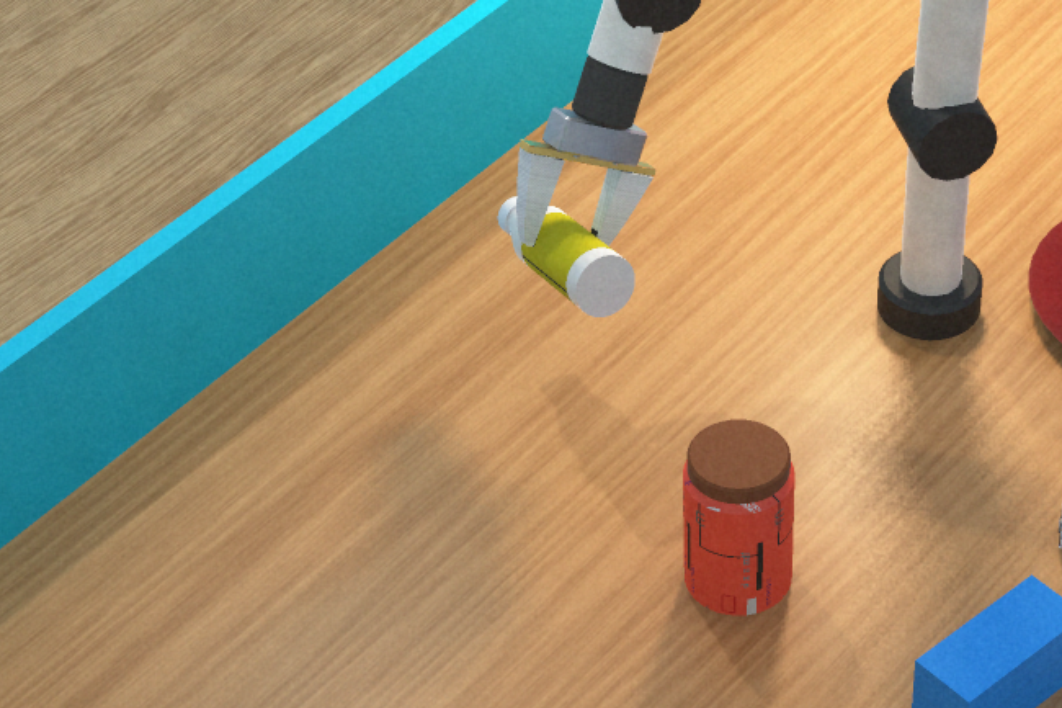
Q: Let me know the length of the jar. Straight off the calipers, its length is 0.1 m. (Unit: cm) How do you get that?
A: Physical size: about 10.0 cm, as given
There's nothing to calculate: the length is 10.0 cm.
